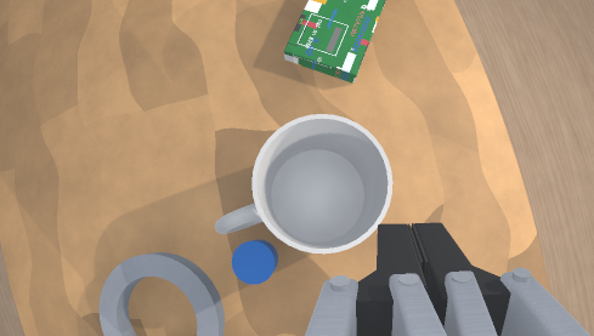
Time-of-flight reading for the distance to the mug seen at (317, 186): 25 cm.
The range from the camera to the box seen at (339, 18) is 25.5 cm.
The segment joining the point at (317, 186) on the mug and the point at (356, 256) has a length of 5.5 cm.
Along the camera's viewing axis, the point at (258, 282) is 21.5 cm out.
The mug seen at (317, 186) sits 25 cm from the camera.
